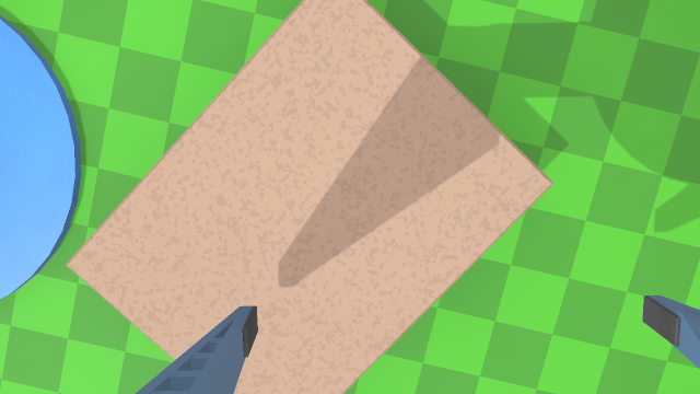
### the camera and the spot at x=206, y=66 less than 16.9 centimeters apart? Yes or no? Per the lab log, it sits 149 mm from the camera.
Yes.

